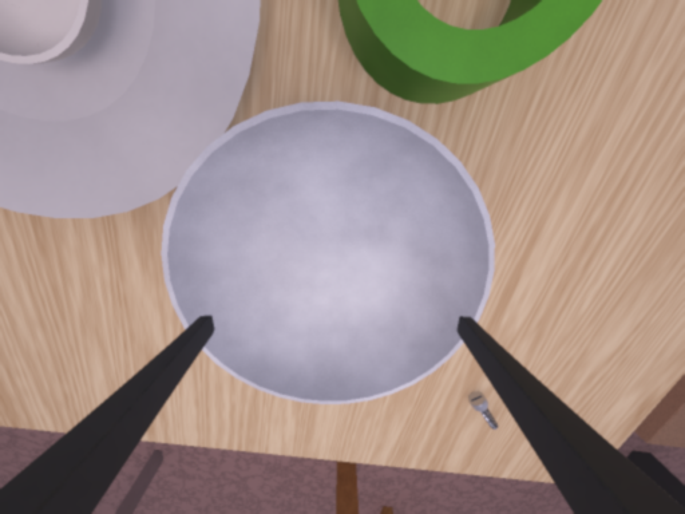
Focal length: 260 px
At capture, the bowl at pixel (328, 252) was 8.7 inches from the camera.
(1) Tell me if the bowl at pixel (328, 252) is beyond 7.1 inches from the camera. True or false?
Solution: True
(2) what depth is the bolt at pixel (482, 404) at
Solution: 10.8 inches
